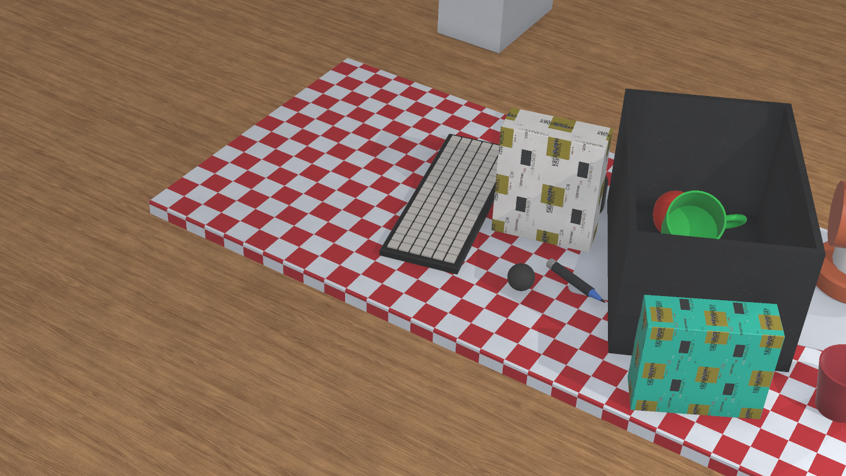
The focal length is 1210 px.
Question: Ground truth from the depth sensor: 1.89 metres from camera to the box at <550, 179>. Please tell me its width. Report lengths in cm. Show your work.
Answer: Distance from the camera ≈ 189.0 cm (from the question)
Edges: (497, 169), (602, 190)
Span in pixels = √((602 - 497)² + (190 - 169)²) = 107 px
Real span = distance from the camera · span in pixels / focal length = 189.0 · 107 / 1210 = 16.7 cm
